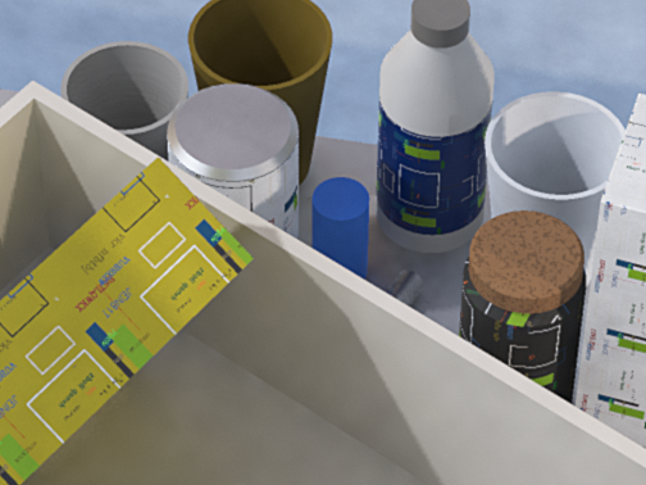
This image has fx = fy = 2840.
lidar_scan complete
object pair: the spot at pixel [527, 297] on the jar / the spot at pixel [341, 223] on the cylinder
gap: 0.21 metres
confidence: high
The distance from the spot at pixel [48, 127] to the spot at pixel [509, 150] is 0.31 metres.
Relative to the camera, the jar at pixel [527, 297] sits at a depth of 1.75 metres.
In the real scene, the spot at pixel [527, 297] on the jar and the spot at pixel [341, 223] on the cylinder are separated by 0.21 metres, point to point.
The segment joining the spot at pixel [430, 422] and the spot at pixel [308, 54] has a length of 0.32 metres.
